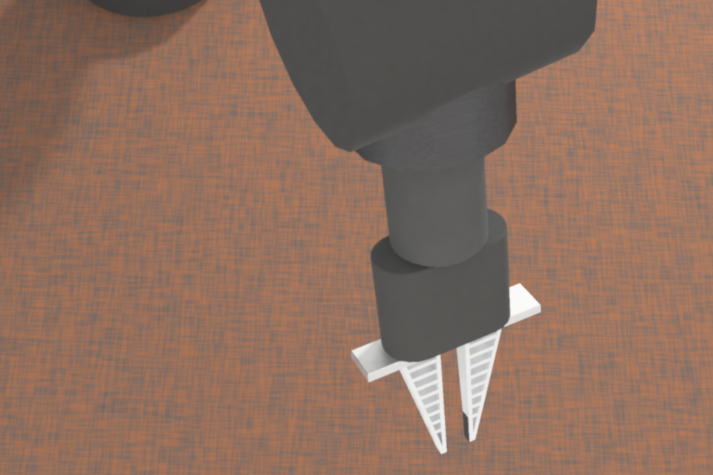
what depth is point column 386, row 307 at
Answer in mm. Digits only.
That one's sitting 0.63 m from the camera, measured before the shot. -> 630
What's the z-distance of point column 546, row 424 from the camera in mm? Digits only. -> 831
